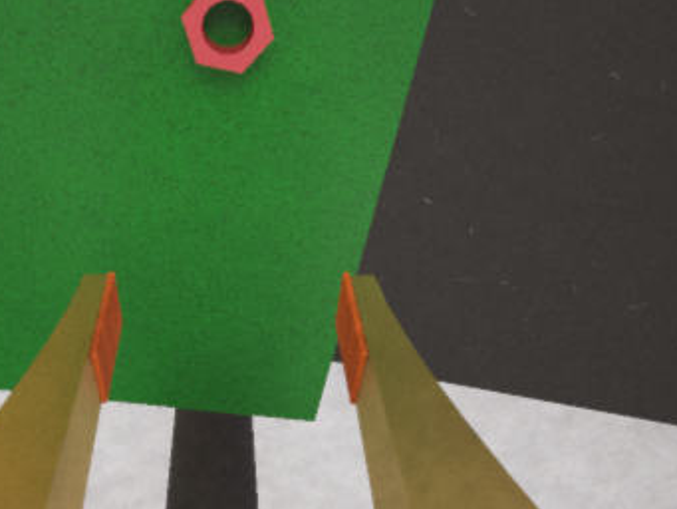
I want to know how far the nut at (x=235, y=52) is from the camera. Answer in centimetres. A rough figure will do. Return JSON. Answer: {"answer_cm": 23}
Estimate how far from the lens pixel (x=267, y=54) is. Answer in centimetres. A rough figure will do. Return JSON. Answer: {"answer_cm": 24}
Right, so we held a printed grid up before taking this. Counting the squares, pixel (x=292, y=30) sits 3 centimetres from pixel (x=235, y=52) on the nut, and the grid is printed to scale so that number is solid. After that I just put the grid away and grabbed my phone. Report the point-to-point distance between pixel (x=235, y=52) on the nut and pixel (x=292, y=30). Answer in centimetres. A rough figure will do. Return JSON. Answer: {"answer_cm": 3}
